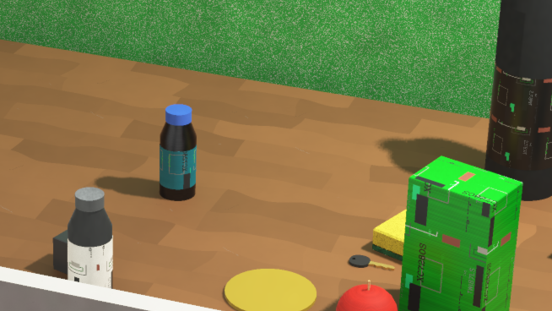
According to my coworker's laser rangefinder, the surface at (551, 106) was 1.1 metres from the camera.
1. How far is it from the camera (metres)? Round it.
It's 1.1 metres, as stated.
